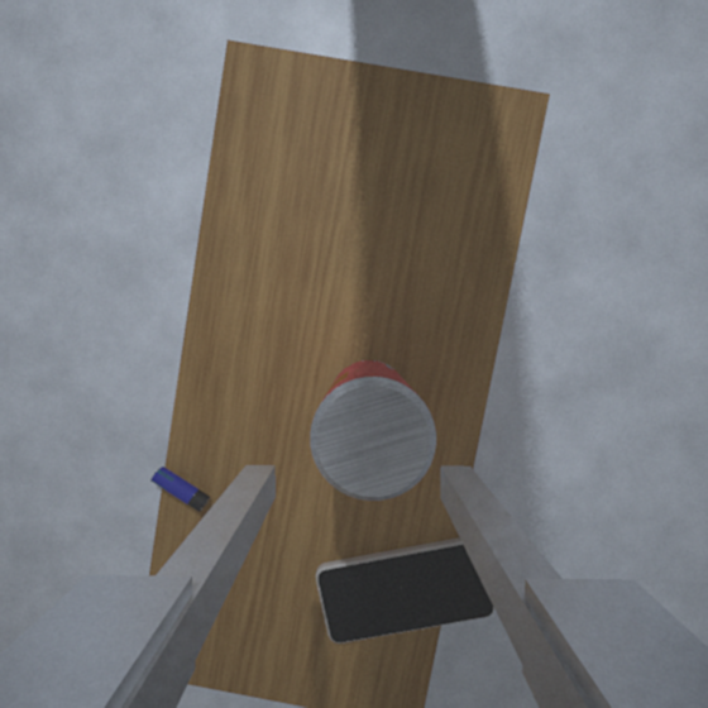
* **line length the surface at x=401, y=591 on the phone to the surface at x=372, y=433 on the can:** 20.9 centimeters.
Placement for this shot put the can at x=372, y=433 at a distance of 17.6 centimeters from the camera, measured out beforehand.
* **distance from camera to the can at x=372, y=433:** 17.6 centimeters.
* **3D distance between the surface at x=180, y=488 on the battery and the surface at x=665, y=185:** 47.5 centimeters.
